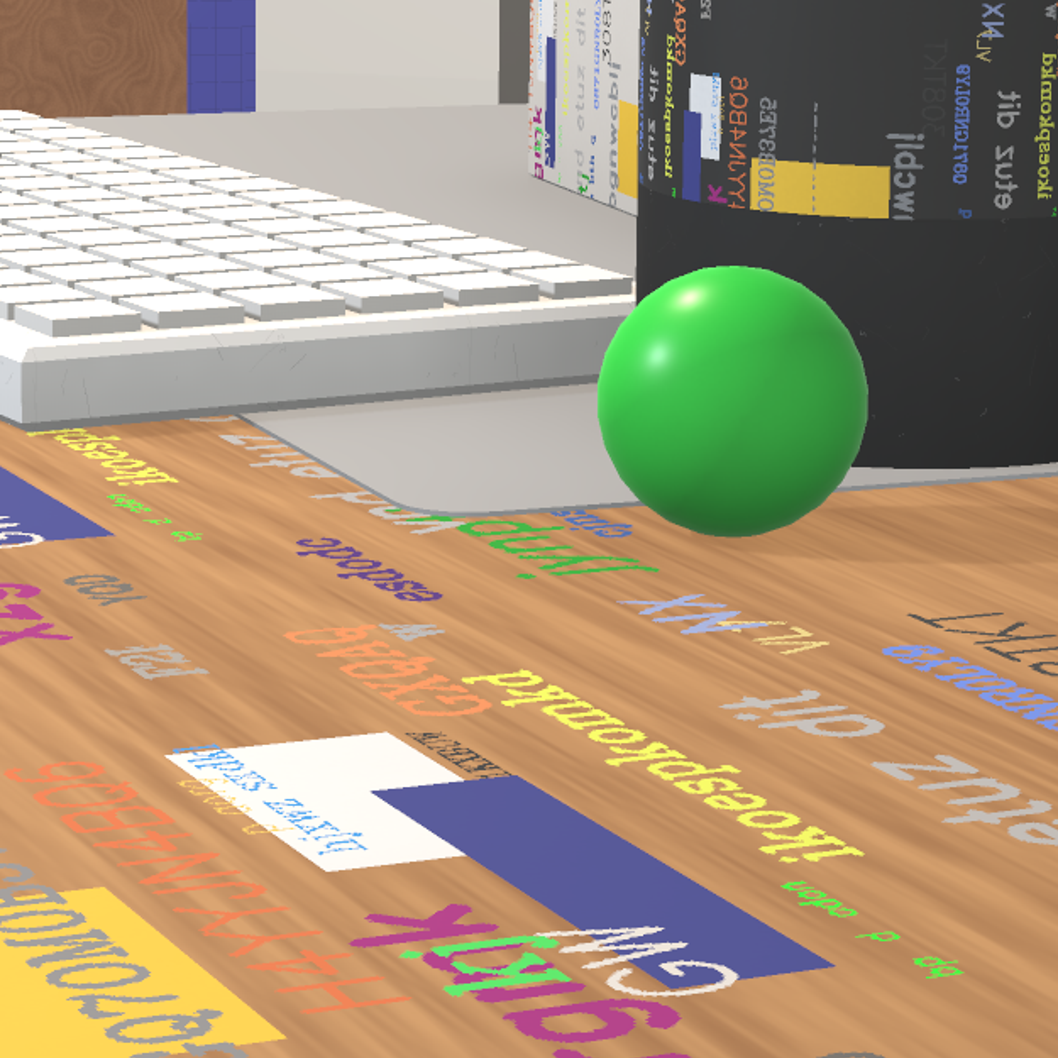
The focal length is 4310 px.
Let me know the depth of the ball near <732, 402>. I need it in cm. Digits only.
61.3
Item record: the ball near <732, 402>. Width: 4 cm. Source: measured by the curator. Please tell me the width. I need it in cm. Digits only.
4
